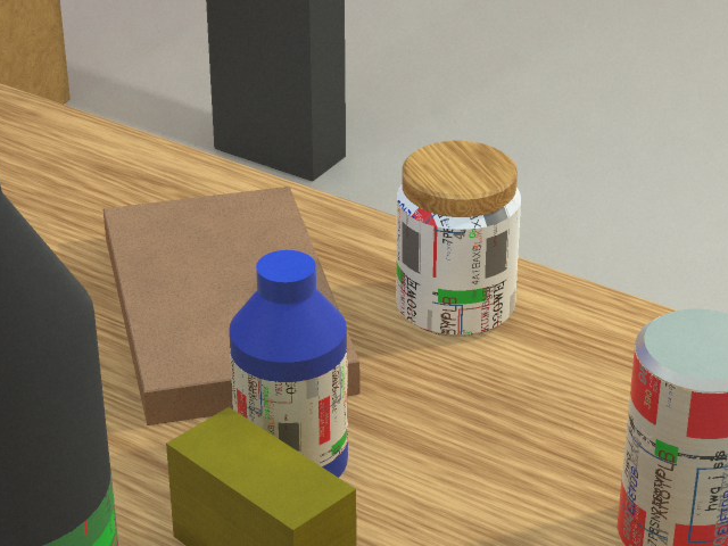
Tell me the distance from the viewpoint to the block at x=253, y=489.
33.7 inches
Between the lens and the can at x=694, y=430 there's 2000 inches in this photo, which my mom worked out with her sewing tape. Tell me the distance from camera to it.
Roughly 33 inches. The 2000 inches figure must have the wrong number or unit.
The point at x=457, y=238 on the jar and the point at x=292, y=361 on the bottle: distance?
6.5 inches
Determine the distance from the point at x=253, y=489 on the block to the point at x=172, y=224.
12.2 inches
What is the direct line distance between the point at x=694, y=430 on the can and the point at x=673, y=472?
1.1 inches
